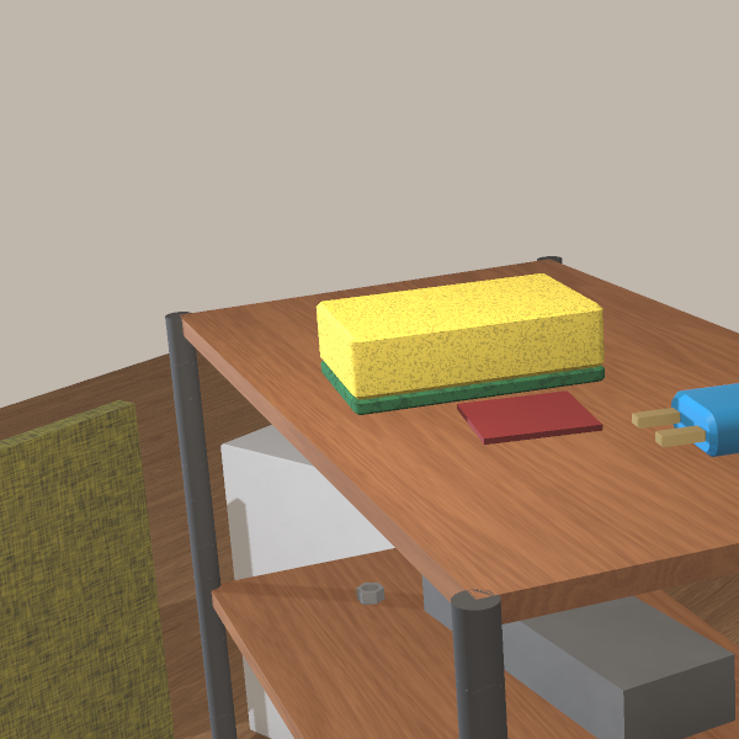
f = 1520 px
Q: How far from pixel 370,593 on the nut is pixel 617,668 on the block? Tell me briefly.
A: Somewhere around 18.2 centimetres.
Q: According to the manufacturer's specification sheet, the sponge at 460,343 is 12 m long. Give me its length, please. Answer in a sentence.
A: I think there's been a mix-up: it looks like 11.8 centimetres, not 12 m.
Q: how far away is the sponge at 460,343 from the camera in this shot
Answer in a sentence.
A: That's 60.6 centimetres.
